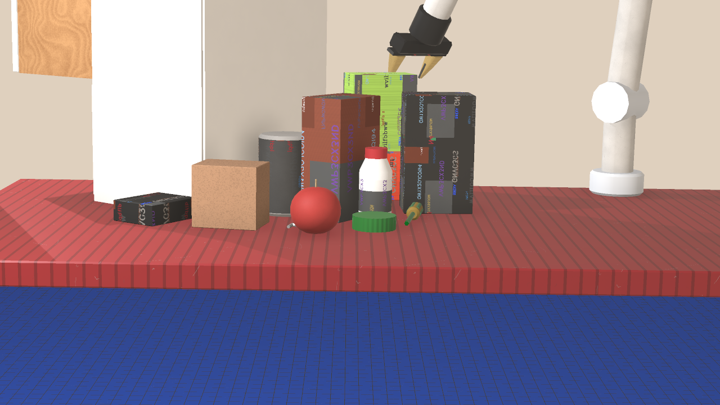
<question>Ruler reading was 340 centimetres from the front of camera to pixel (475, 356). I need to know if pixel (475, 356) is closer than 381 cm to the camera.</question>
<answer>yep</answer>
